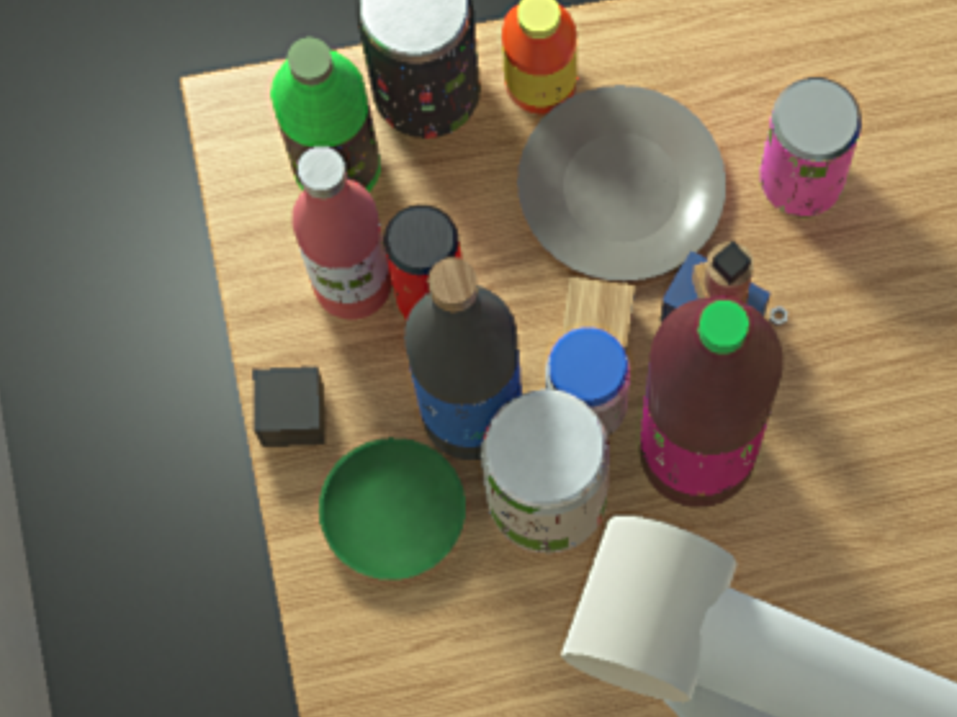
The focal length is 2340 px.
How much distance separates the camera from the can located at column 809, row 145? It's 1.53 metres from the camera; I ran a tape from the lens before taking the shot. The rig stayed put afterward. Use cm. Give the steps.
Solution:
Depth = 153.0 cm (as stated)
Answer: 153.0 cm
